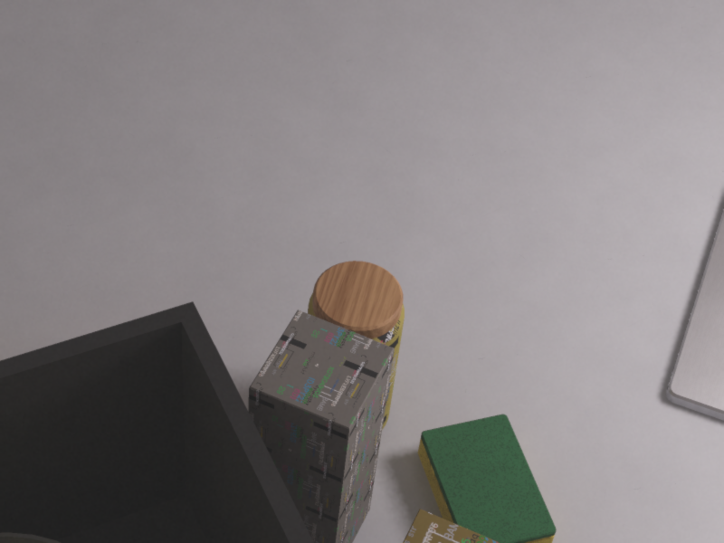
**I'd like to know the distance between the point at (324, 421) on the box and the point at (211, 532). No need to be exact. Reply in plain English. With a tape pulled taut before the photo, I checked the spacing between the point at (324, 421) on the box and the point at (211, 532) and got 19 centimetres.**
The point at (324, 421) on the box and the point at (211, 532) are 19 centimetres apart.

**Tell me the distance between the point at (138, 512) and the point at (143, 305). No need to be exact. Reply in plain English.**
The vector from the point at (138, 512) to the point at (143, 305) has a length of 20 centimetres.

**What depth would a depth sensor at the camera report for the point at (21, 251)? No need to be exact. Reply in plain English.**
In camera coordinates, the point at (21, 251) has a depth of 130 centimetres.

